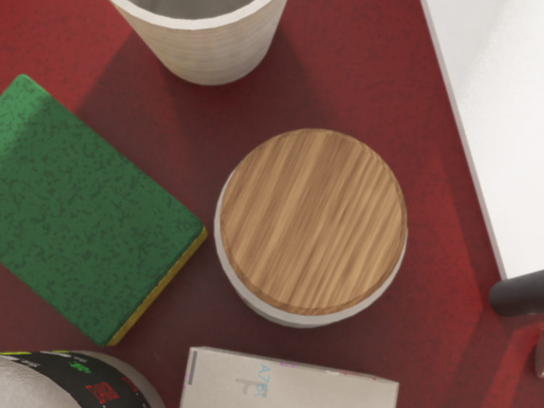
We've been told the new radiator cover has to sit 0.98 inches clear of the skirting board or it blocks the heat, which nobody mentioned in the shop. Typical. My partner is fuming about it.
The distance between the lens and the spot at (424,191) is 16.1 inches.
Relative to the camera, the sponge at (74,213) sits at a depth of 14.8 inches.
